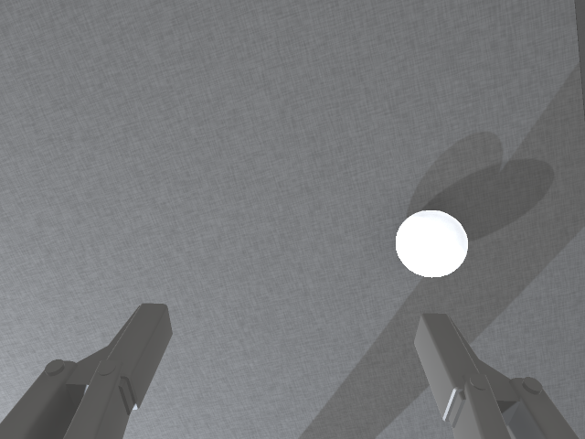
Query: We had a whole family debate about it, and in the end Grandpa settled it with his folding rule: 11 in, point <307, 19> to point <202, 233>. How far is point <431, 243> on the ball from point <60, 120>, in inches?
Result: 17.8 in
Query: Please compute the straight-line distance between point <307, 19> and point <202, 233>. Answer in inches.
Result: The stated value is 11 in.
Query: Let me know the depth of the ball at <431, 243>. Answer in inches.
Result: 13.8 in.
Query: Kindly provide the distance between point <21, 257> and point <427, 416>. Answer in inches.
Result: It comes to 24.1 in.
